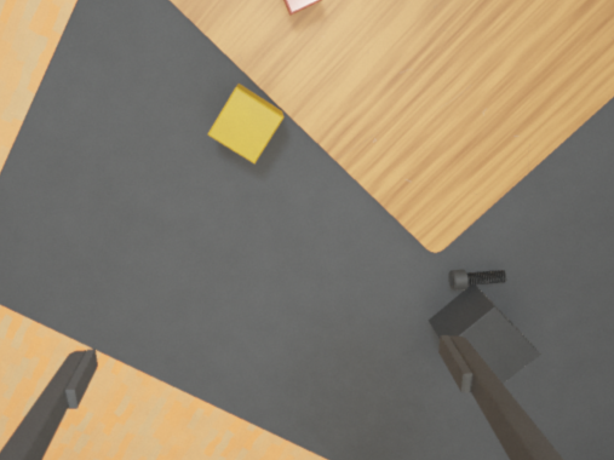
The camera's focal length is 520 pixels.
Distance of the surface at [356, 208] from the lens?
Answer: About 0.47 metres
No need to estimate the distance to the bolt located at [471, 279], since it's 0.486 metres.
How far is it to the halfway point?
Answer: 0.243 metres
